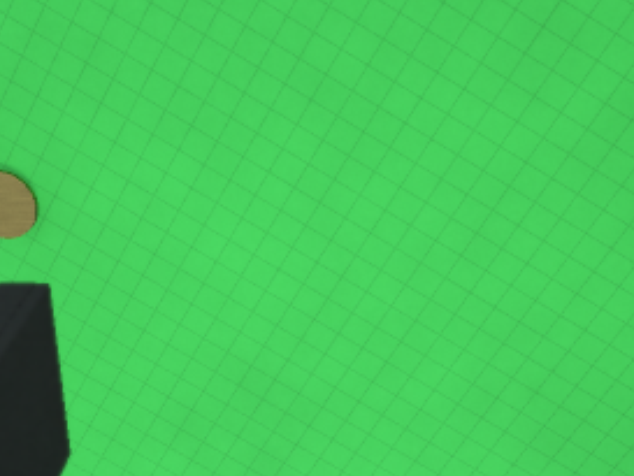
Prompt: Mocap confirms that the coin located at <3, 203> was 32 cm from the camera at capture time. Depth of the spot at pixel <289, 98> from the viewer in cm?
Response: 29 cm

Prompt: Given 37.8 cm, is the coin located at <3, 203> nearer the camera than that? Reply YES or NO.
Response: YES

